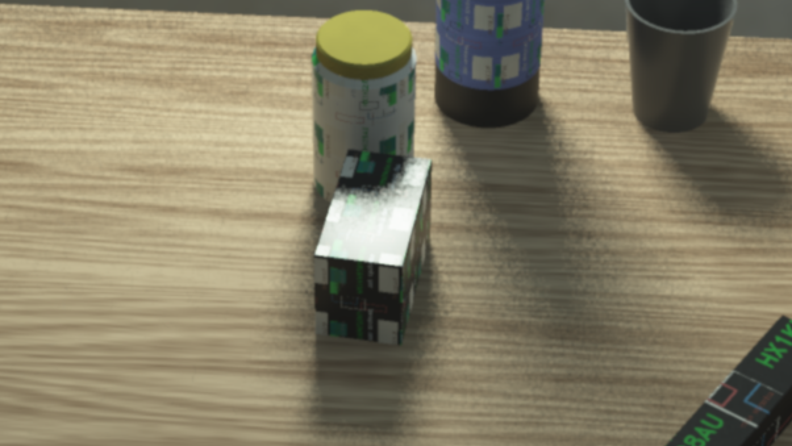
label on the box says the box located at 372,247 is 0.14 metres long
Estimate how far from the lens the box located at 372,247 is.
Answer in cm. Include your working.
Real span ≈ 14.0 cm (as stated)
Opposite edges: (359, 338), (384, 154)
Span in the image = √((384 − 359)² + (338 − 154)²) = 186 px
Focal length ≈ 2400 px
Depth = focal length × real span / span in the image = 2400 × 14.0 / 186 = 180.6 cm
